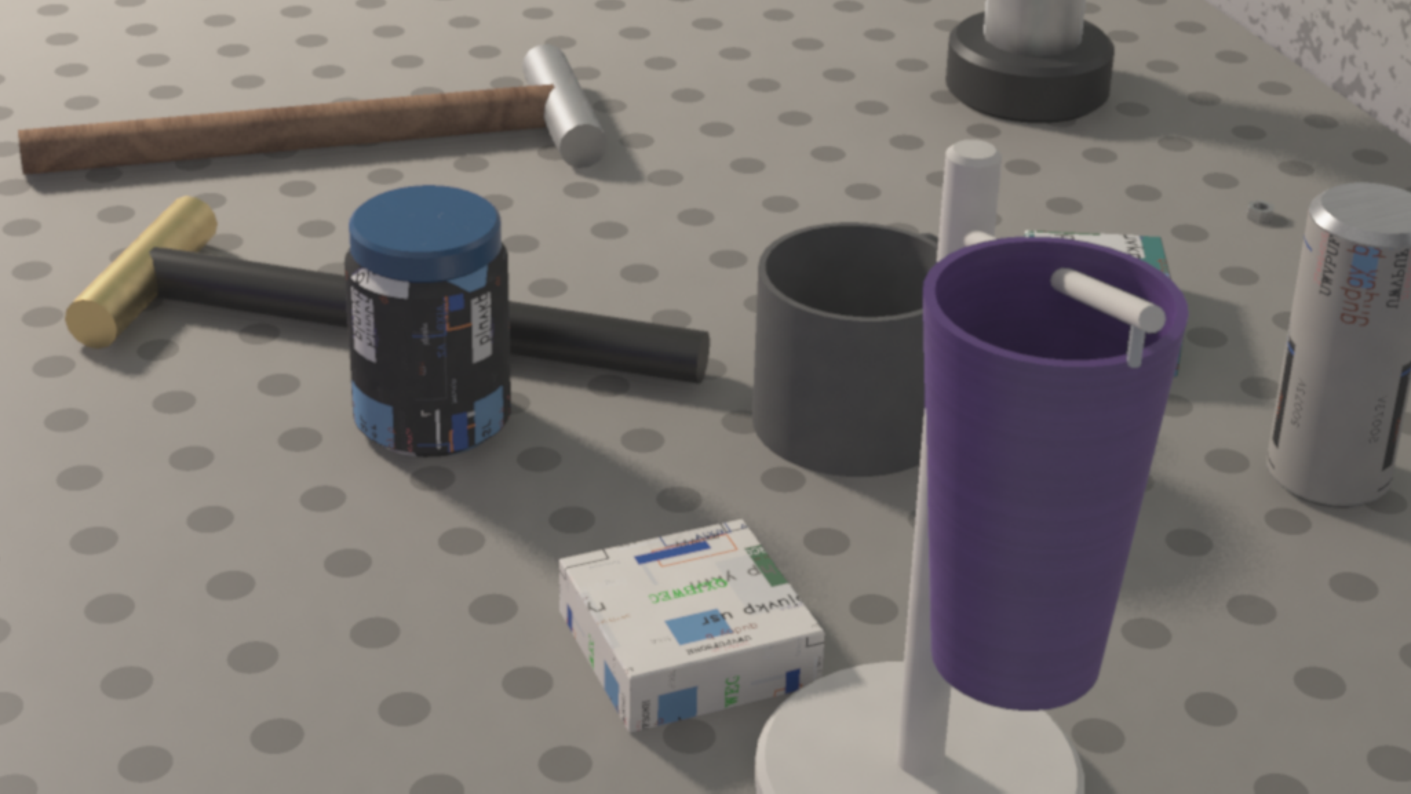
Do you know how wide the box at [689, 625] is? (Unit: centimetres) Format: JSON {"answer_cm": 8.5}
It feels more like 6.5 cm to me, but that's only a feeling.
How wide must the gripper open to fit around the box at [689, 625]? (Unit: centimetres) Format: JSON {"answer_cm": 8.5}
